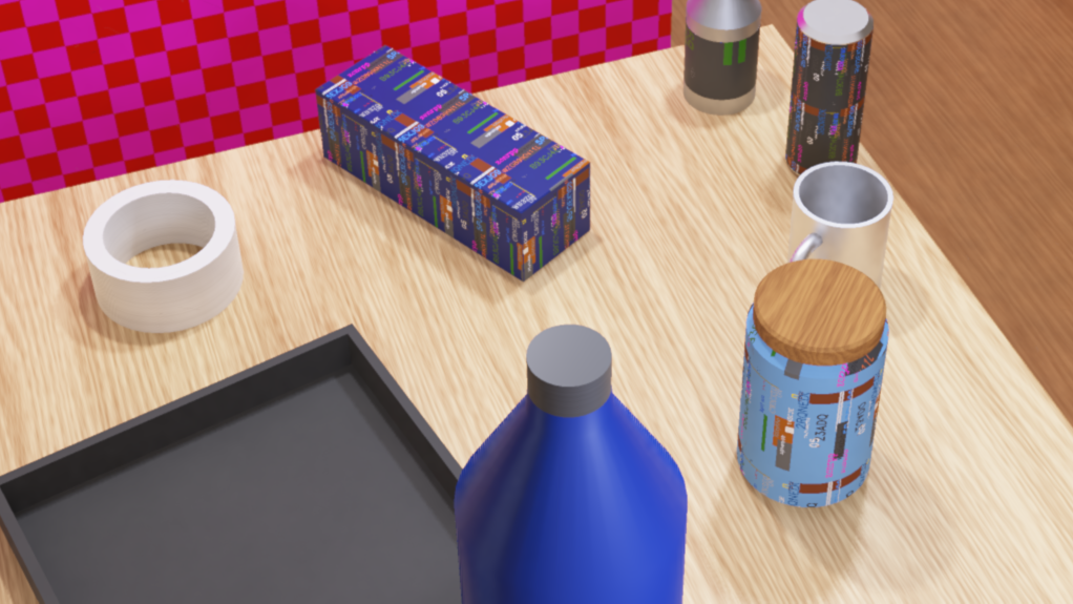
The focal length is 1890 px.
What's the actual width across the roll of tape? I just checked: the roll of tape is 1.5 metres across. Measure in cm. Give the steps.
1.5 metres can't be right, so I'll go by the picture.
Depth ≈ 126.3 cm
Edges: (89, 269), (238, 243)
Size in pixels = √((238 - 89)² + (269 - 243)²) = 151 px
Real size = depth × size in pixels / focal length = 126.3 × 151 / 1890 = 10.1 cm
